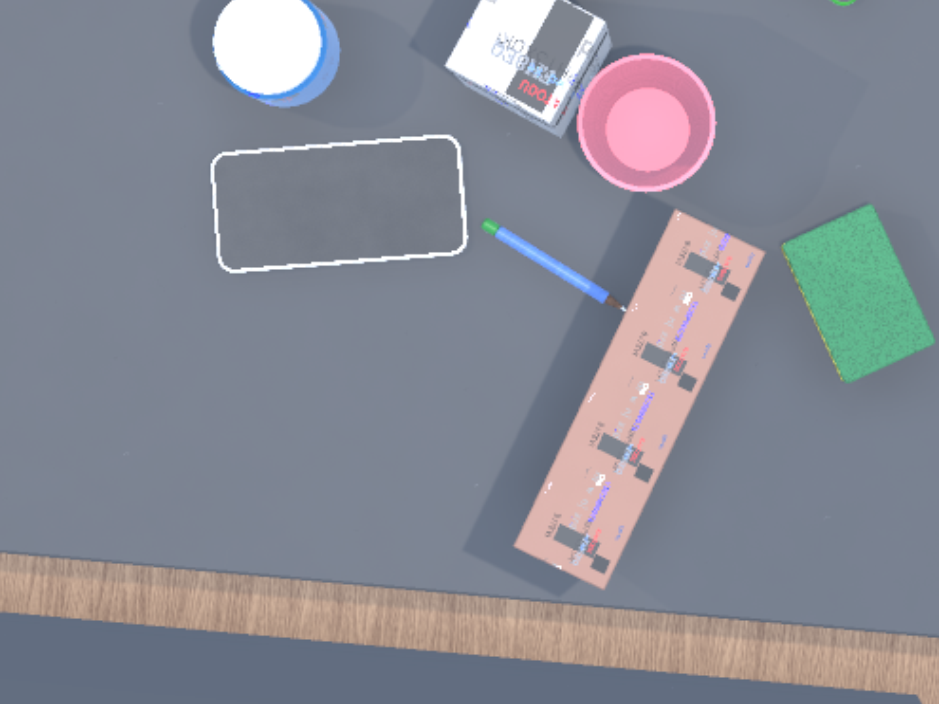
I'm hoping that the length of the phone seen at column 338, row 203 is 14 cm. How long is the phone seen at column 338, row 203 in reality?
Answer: 16 cm
